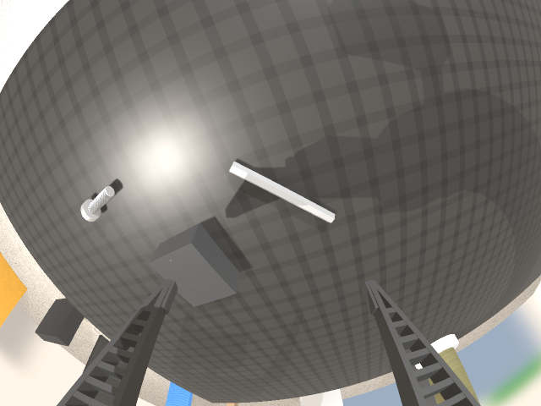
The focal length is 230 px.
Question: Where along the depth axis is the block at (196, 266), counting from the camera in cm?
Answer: approx. 12.8 cm

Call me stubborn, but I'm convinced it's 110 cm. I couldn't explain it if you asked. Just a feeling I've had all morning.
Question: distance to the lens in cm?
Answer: approx. 12.8 cm

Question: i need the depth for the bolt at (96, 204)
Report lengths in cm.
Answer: approx. 11.8 cm

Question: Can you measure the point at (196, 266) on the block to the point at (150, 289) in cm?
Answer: approx. 8.1 cm

